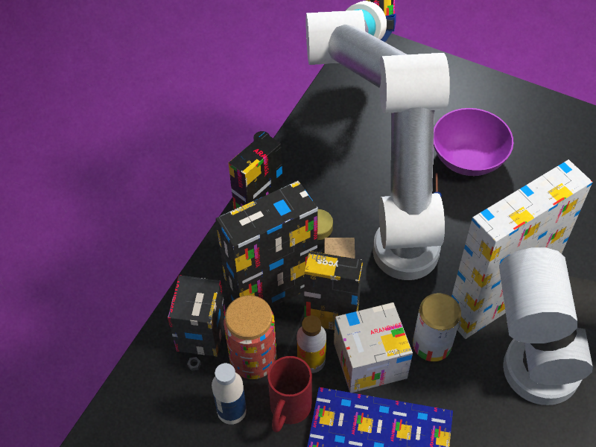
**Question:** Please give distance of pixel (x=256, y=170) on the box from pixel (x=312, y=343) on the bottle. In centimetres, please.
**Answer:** Approx. 32 centimeters.

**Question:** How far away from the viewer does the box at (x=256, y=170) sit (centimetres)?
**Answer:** Approx. 154 centimeters.

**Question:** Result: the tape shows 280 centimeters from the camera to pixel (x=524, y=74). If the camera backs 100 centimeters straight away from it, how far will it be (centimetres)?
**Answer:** 380 centimeters.

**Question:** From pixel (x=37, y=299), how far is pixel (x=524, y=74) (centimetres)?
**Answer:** Approx. 159 centimeters.

